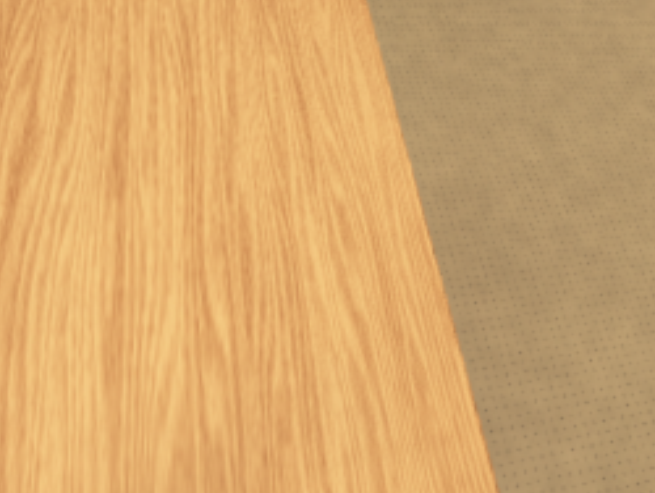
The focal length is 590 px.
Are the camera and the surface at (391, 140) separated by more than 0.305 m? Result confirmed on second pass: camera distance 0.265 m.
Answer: no
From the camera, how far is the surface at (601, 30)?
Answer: The depth is 1.124 m.
